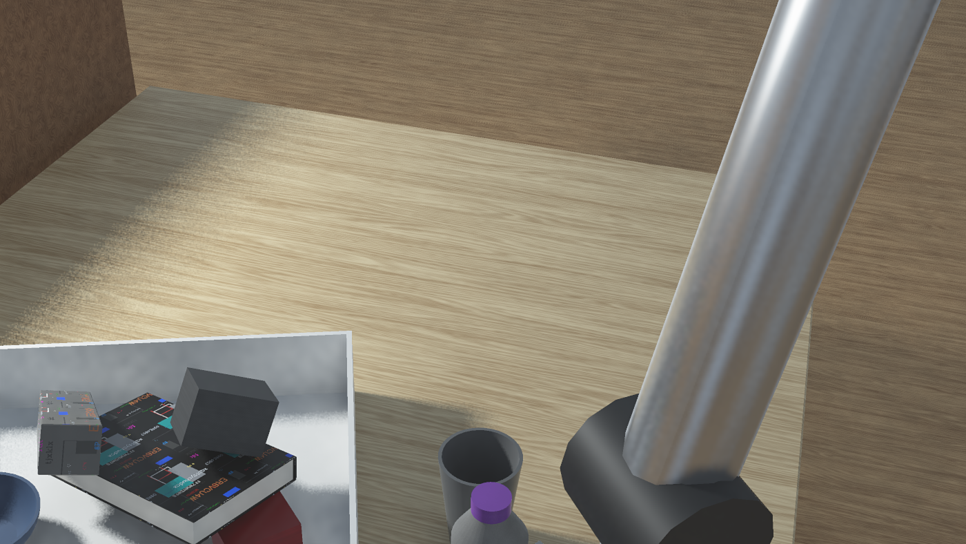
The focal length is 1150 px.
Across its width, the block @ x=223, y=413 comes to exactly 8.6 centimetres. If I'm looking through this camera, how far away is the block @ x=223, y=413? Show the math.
Actual span = 8.6 cm (as stated)
Edge pixels: (175, 405), (272, 422)
Apparent span = √((272 - 175)² + (422 - 405)²) = 98 px
Depth = focal length · actual span / apparent span = 1150 · 8.6 / 98 = 100.9 cm
